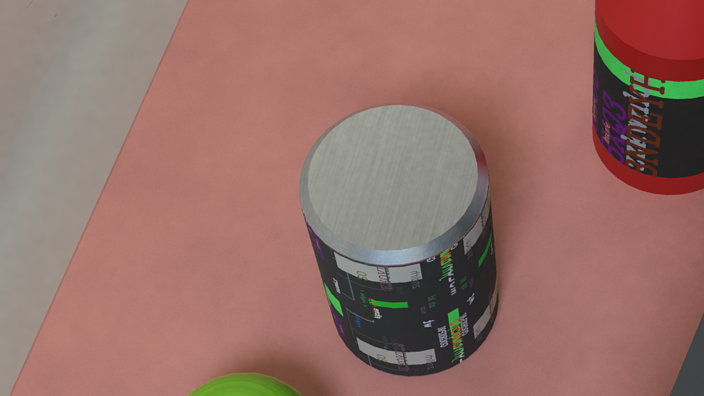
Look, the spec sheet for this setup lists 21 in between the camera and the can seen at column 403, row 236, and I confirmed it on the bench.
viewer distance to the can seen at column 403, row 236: 21 in
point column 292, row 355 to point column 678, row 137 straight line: 7 in
